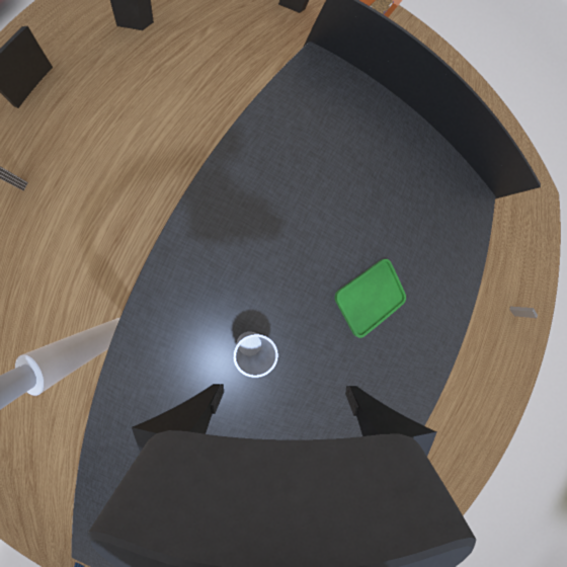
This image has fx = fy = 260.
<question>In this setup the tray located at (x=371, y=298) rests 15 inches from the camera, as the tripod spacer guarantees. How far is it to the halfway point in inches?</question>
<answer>7.5 inches</answer>
